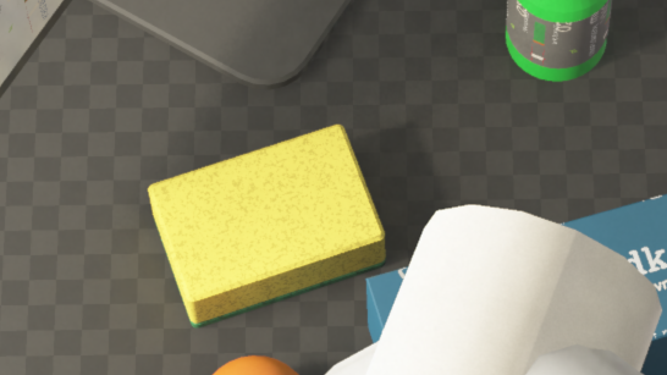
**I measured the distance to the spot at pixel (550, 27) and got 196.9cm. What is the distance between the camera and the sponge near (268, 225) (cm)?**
194.5

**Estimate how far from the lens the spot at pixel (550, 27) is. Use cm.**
196.9

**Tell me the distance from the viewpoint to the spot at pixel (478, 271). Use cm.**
141.6

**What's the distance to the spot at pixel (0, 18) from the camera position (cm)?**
179

